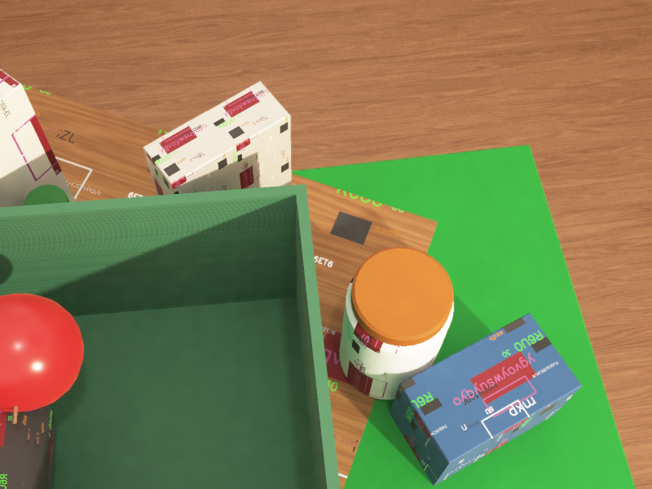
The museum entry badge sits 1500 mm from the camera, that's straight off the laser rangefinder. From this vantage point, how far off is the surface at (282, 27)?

~2044 mm

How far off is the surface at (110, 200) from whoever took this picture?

~548 mm

